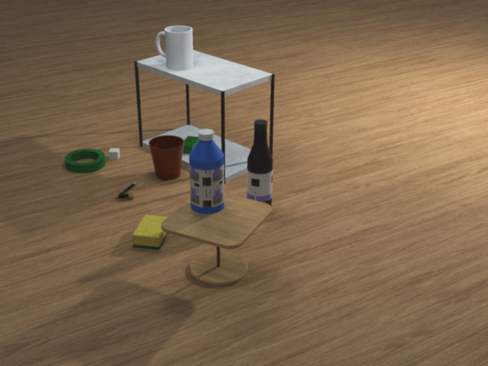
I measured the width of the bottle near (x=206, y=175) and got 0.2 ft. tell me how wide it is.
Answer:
0.2 ft wide.
